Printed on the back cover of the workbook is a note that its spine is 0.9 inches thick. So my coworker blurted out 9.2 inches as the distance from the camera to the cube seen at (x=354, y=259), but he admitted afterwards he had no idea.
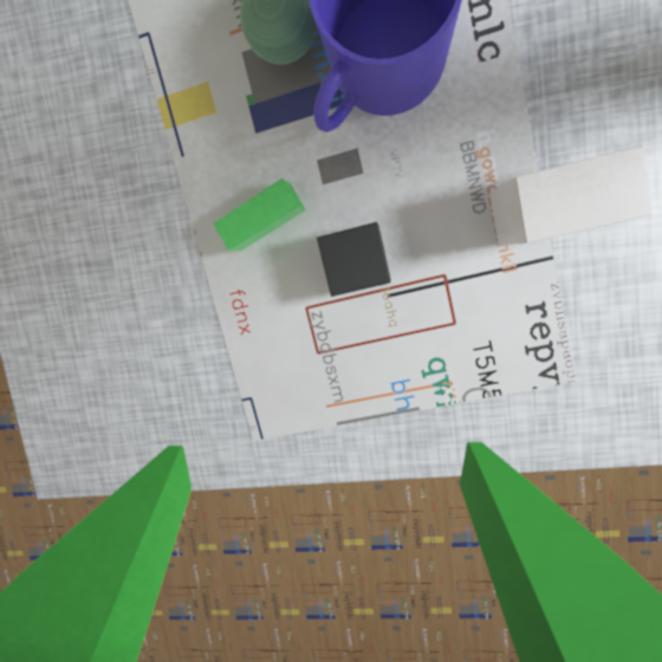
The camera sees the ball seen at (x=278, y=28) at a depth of 12.4 inches.
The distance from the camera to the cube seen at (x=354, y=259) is 13.3 inches.
